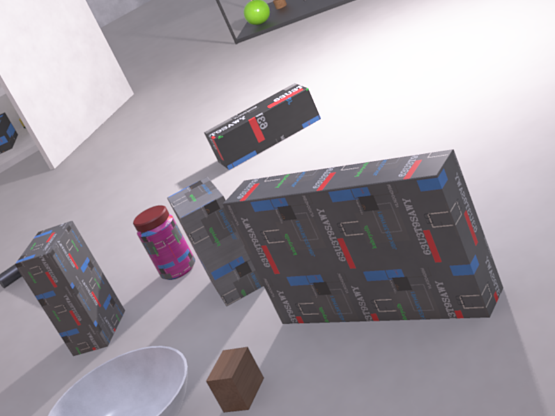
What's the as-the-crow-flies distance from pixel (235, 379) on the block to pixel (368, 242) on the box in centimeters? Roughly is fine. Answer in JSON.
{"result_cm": 22}
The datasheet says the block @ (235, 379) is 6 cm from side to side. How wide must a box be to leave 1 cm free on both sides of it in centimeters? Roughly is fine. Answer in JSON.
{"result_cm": 8}
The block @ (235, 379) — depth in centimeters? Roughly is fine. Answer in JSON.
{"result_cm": 97}
